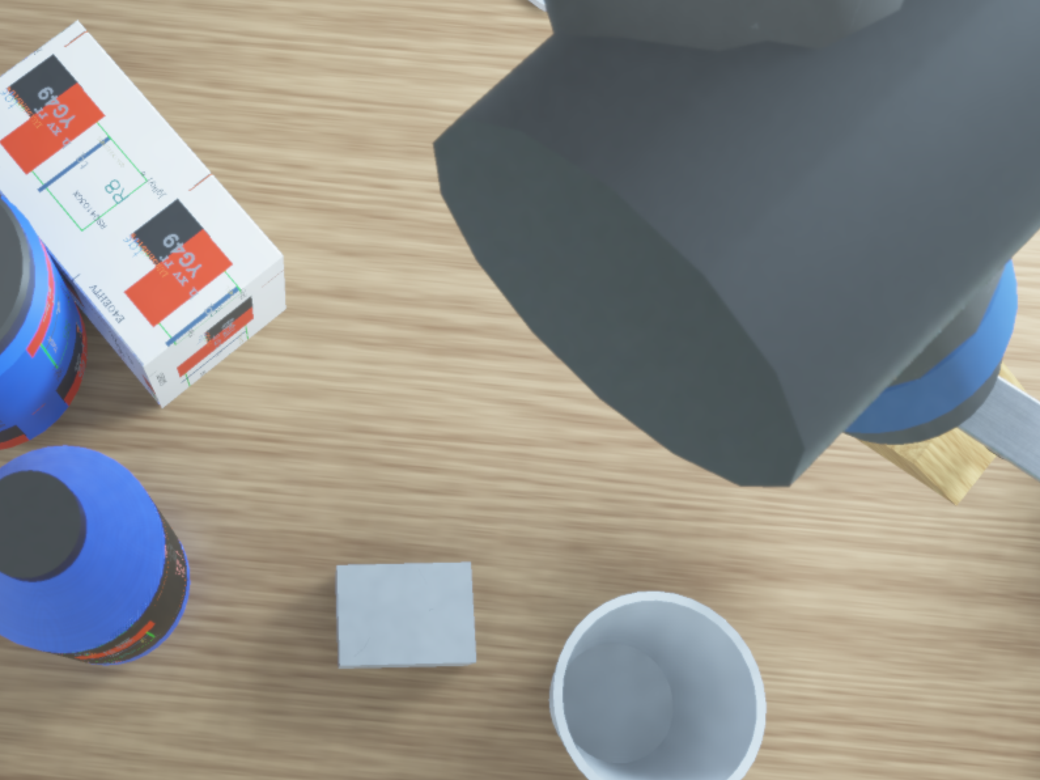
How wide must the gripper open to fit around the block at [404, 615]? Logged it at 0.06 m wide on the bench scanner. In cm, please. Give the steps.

Real size = 6.0 cm (your figure)
So the width is 6.0 cm.
